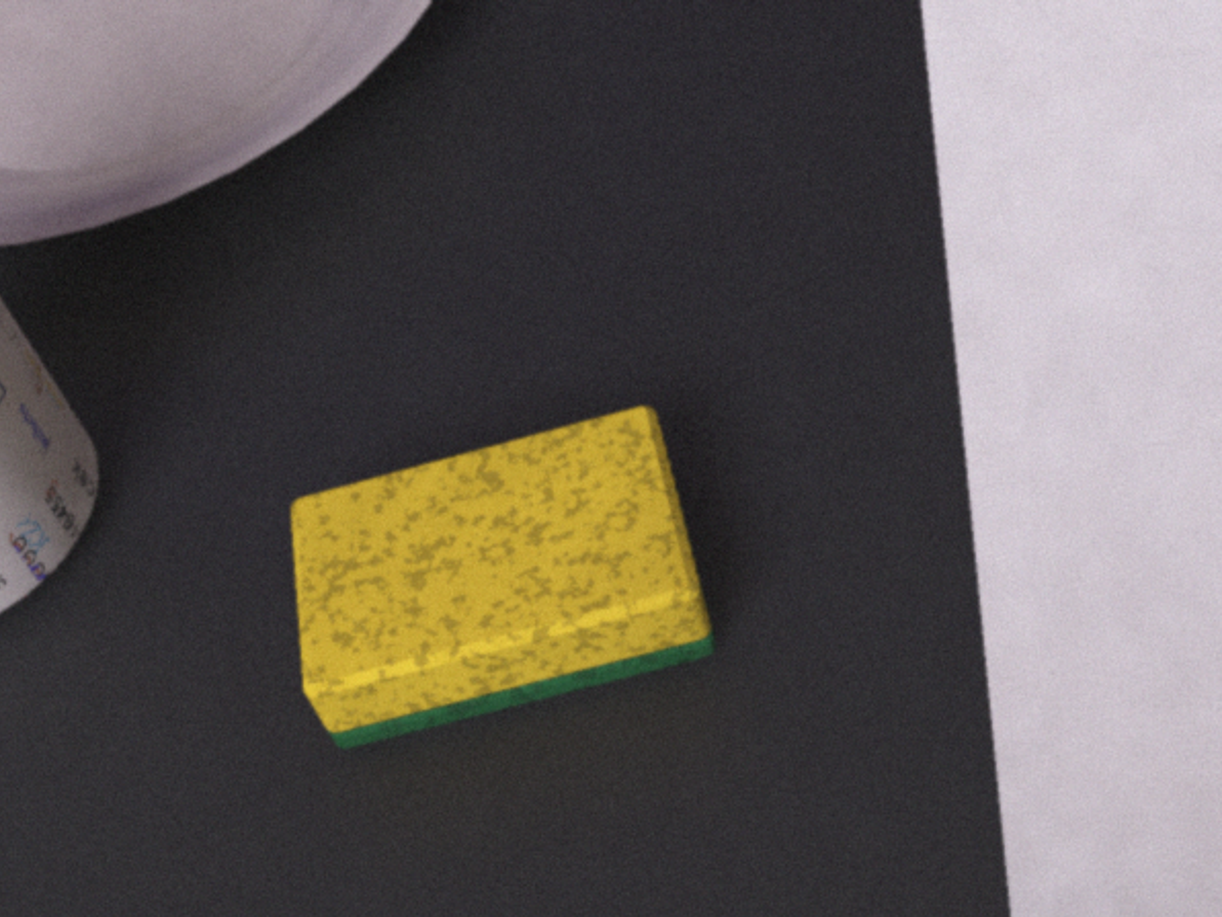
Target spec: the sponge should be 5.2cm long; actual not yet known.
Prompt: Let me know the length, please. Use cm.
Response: 8.8

